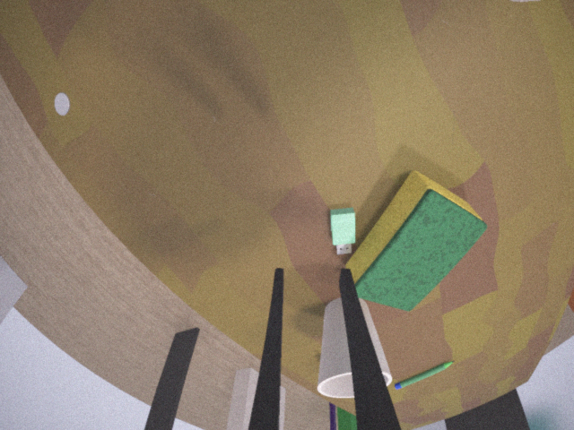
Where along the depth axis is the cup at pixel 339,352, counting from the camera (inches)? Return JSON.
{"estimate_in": 8}
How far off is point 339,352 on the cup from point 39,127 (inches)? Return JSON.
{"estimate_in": 13.6}
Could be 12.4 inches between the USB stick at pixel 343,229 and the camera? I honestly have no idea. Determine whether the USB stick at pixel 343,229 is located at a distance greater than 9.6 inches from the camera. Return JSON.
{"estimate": false}
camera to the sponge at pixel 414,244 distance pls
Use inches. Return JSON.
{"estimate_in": 6.9}
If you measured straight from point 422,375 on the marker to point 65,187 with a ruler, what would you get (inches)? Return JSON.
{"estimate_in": 70.1}
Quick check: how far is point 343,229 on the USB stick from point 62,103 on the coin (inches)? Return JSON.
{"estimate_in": 10.3}
